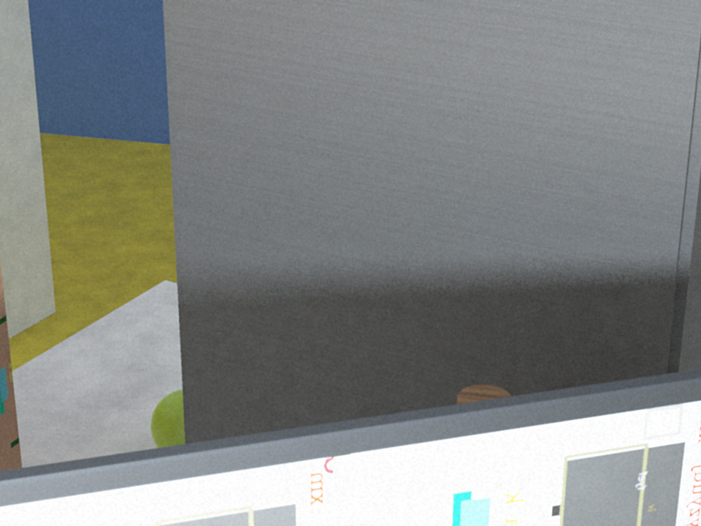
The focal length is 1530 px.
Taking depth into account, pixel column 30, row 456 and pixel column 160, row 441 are 12.3 centimetres apart.
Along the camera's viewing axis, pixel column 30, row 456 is 134.7 centimetres out.
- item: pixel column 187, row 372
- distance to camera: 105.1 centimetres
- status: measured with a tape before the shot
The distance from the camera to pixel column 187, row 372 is 105.1 centimetres.
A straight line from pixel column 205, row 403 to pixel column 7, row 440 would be 15.7 centimetres long.
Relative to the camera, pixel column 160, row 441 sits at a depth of 131.5 centimetres.
